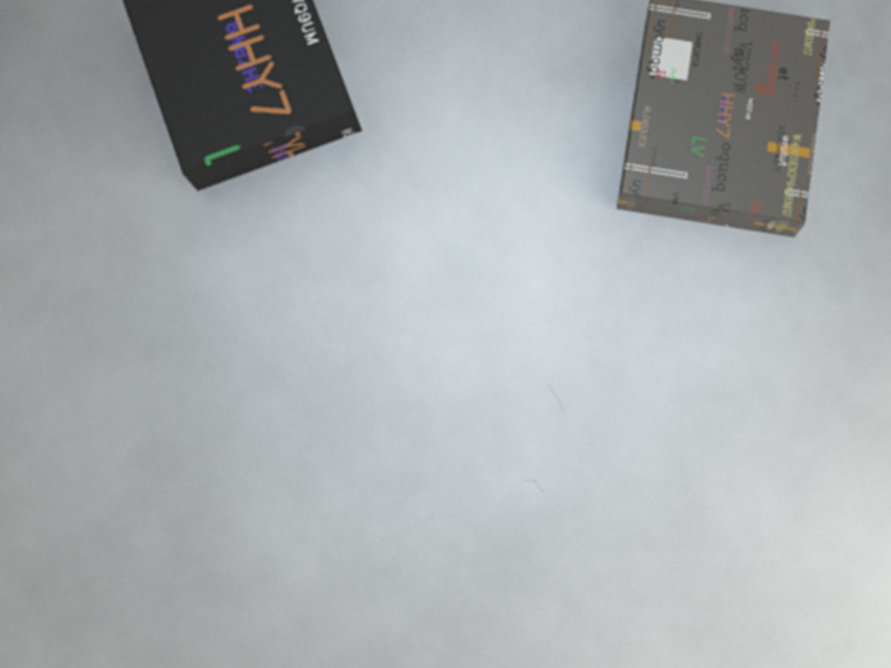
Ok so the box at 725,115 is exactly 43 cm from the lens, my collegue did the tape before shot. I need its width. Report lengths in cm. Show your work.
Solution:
Distance from the camera = 43.0 cm (your figure)
Edges: (634, 101), (816, 129)
Size in pixels = √((816 − 634)² + (129 − 101)²) = 184 px
Focal length ≈ 1470 px
Physical size = distance from the camera × size in pixels / focal length = 43.0 × 184 / 1470 = 5.4 cm
